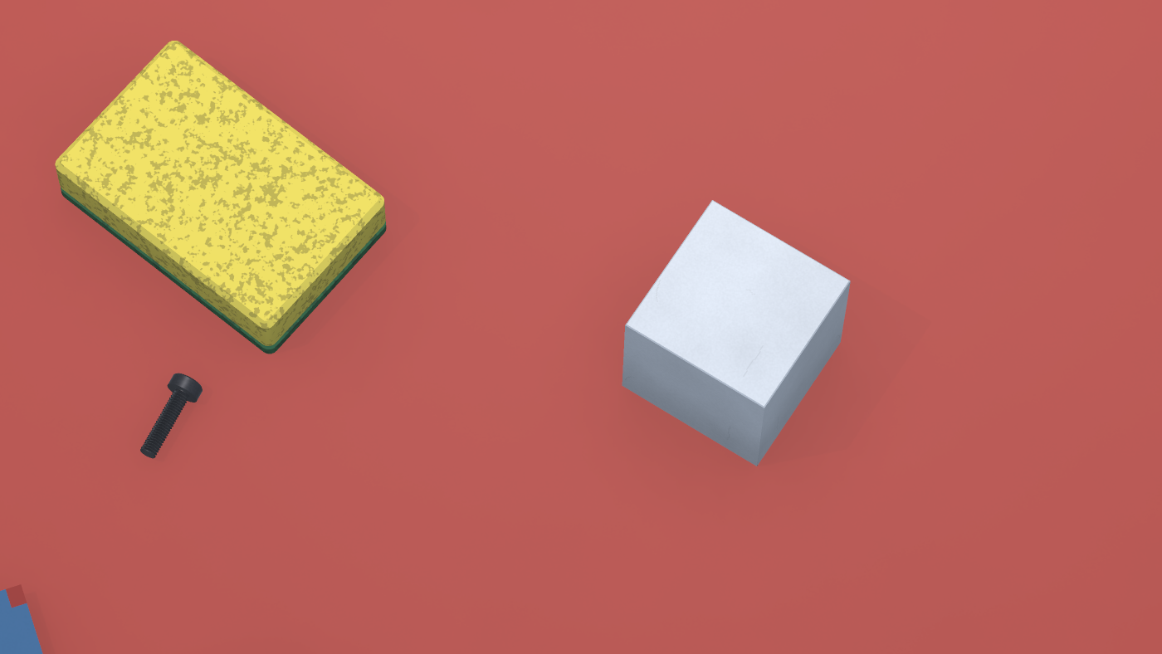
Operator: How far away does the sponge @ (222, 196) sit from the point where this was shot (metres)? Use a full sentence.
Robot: Along the camera's viewing axis, the sponge @ (222, 196) is 1.55 m out.
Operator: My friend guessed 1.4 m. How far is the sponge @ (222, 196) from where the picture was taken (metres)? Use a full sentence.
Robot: The sponge @ (222, 196) has a depth from the camera of 1.55 m.
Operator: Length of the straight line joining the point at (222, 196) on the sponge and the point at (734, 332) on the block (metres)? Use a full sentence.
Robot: The distance from the point at (222, 196) on the sponge to the point at (734, 332) on the block is 0.19 m.
